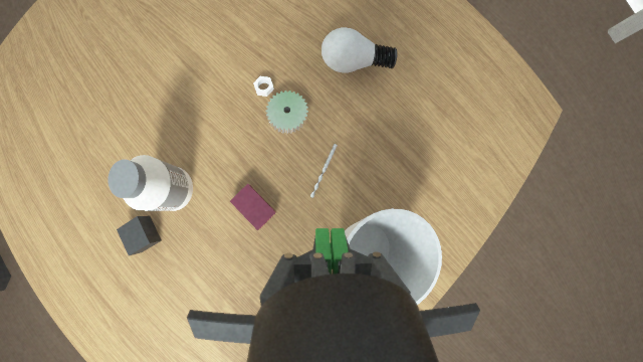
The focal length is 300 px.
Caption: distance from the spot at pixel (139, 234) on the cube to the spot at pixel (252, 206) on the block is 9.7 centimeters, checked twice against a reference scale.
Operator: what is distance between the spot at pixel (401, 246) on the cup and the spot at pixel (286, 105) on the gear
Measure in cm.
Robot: 14.6 centimeters
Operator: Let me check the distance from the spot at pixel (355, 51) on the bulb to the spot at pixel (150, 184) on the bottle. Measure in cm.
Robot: 18 centimeters
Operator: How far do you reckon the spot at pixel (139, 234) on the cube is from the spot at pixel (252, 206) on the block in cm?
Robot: 9.7 centimeters
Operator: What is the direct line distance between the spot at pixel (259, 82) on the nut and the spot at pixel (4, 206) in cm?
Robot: 34.1 centimeters
